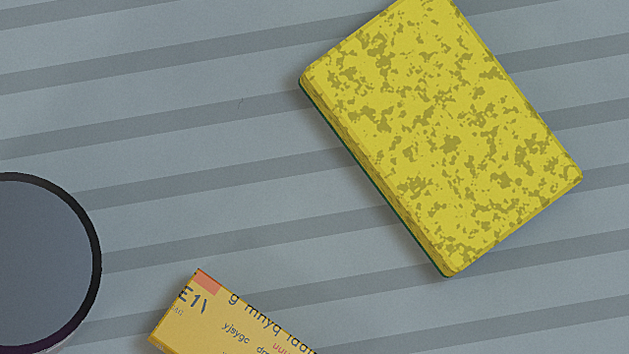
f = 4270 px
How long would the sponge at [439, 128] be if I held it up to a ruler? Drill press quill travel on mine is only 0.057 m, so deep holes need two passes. Approx. 0.11 m
